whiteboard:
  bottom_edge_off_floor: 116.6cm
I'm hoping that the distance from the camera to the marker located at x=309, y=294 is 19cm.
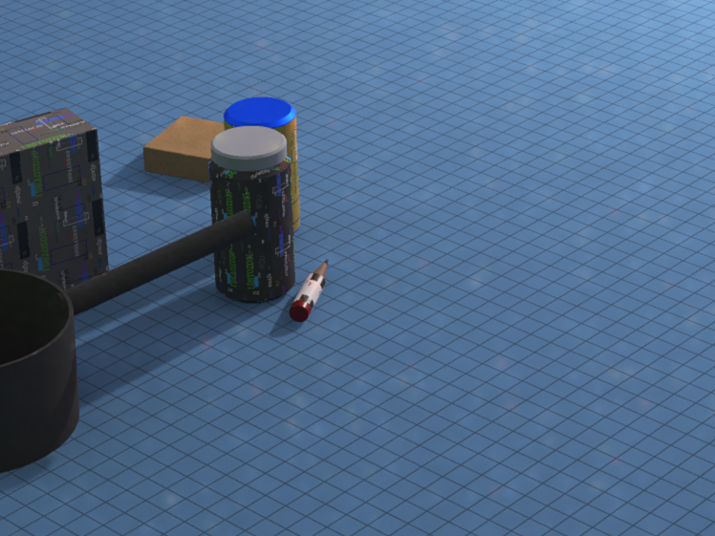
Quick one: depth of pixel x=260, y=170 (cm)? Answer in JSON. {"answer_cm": 192}
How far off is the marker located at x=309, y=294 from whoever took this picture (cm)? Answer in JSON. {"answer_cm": 196}
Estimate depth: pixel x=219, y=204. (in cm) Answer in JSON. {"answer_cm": 195}
